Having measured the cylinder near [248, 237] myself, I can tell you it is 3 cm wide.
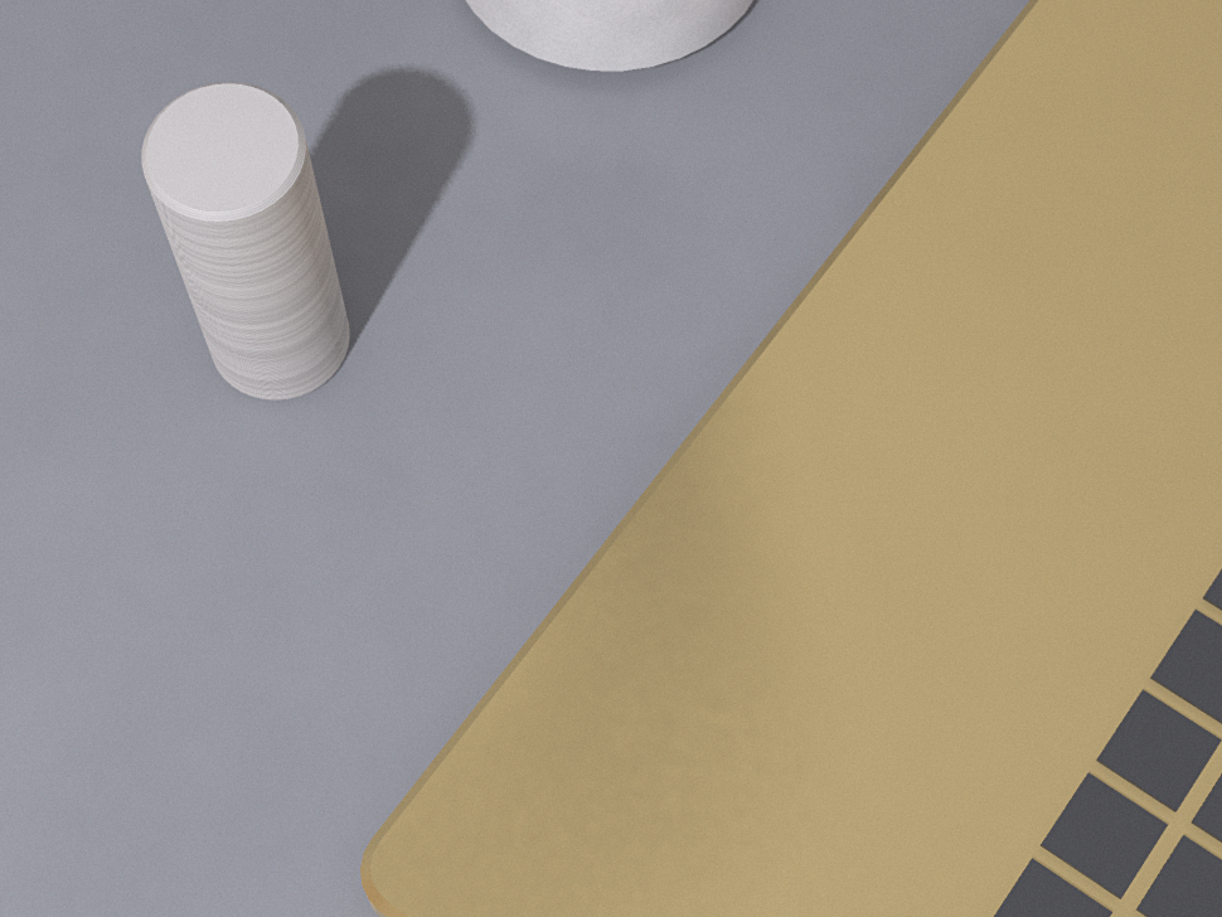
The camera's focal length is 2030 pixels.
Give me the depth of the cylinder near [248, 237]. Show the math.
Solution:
True size = 3.0 cm (from the question)
Opposite edges: (178, 265), (323, 217)
Apparent size = sqrt((323 - 178)^2 + (265 - 217)^2) = 153 px
Distance from the camera = focal length * true size / apparent size = 2030 * 3.0 / 153 = 39.8 cm
